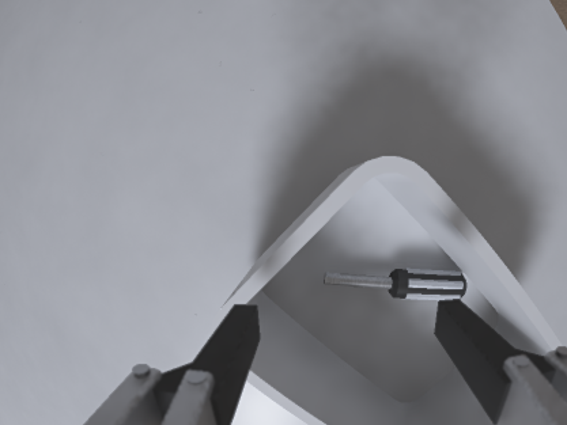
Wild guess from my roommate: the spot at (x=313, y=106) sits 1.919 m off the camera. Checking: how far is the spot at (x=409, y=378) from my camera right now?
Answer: 0.218 m
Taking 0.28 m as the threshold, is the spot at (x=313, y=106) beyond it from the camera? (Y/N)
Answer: N
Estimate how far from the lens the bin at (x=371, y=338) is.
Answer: 0.218 m
